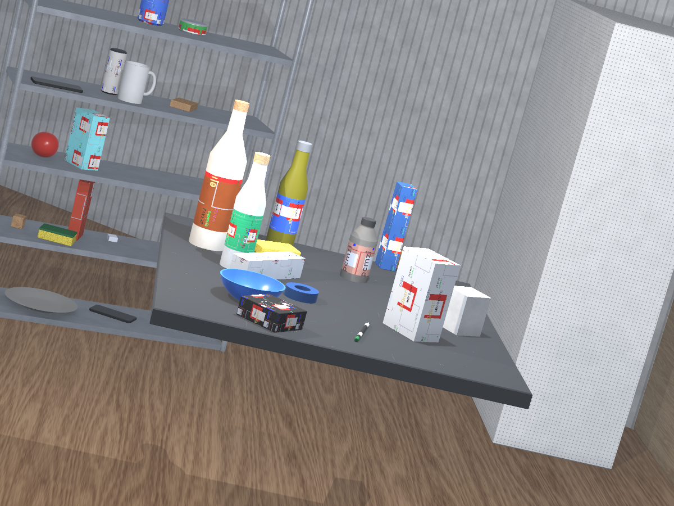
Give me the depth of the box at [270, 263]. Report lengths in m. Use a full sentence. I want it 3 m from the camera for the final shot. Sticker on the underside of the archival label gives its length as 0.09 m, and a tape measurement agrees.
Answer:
The distance from the camera to the box at [270, 263] is 3.28 m.
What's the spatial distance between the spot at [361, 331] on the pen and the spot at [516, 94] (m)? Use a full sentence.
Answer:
Taking depth into account, the spot at [361, 331] on the pen and the spot at [516, 94] are 2.8 m apart.
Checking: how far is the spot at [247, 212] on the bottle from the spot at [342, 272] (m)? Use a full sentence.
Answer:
The straight-line distance between the spot at [247, 212] on the bottle and the spot at [342, 272] is 0.3 m.
